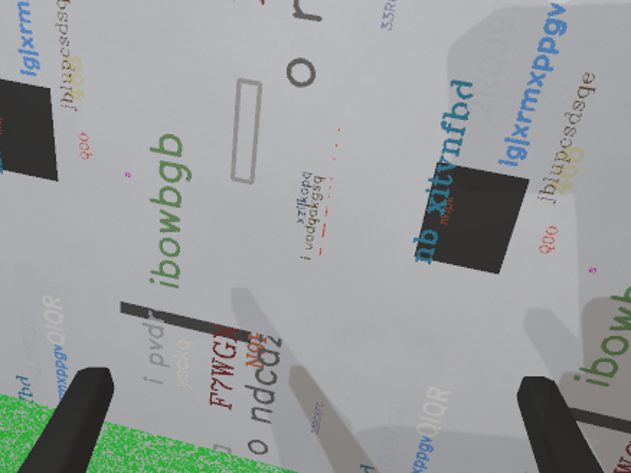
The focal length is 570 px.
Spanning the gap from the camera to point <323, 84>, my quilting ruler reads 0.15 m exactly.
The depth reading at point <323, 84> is 0.15 m.
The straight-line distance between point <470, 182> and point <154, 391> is 0.136 m.
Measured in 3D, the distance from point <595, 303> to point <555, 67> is 0.067 m.
